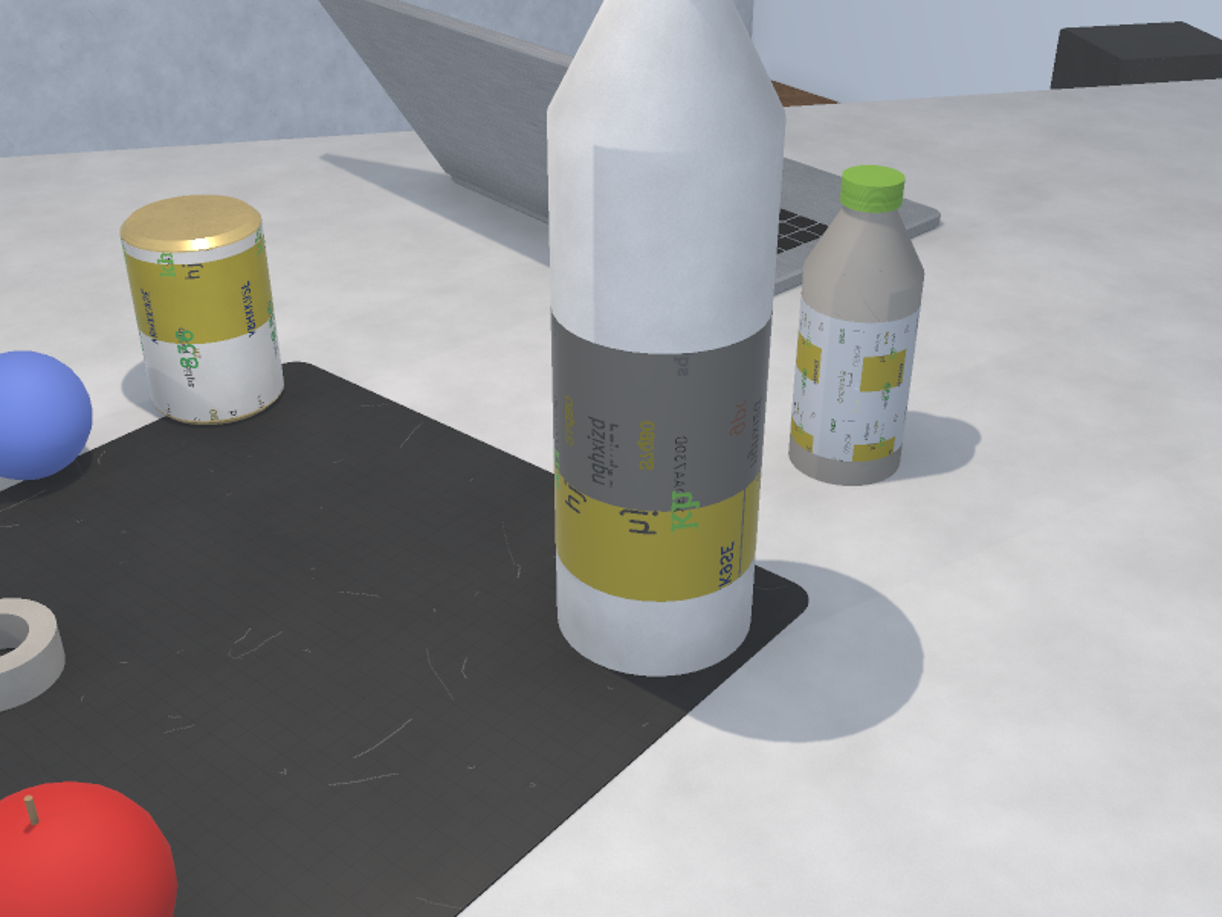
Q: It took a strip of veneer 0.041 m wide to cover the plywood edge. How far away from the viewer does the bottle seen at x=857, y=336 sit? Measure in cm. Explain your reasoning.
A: Real size ≈ 5.9 cm
Opposite edges: (798, 320), (917, 330)
Apparent size = √((917 − 798)² + (330 − 320)²) = 119 px
Focal length ≈ 1400 px
Depth = focal length × real size / apparent size = 1400 × 5.9 / 119 = 69.4 cm
